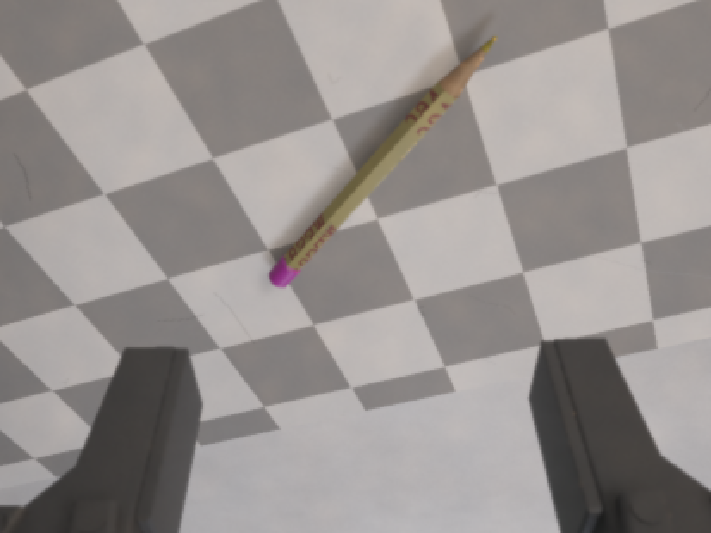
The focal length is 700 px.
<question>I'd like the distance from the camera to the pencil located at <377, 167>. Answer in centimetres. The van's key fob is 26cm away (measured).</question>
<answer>19.3cm</answer>
